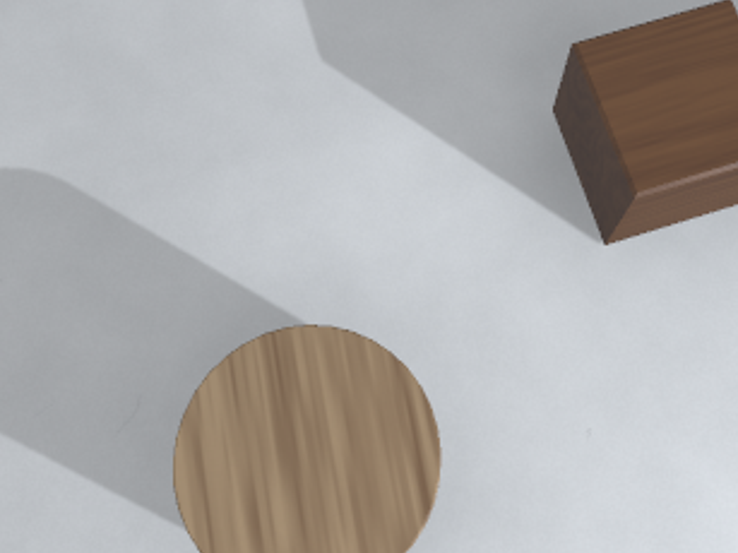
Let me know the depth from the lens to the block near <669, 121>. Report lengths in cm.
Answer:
20.9 centimetres.
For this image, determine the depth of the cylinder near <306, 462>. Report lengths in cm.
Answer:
19.6 centimetres.
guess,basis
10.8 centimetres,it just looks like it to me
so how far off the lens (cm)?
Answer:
19.6 centimetres.
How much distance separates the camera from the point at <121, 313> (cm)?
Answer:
24.8 centimetres.
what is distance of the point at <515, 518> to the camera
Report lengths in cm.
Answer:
23 centimetres.
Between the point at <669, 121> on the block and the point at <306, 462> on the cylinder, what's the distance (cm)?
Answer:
10.8 centimetres.
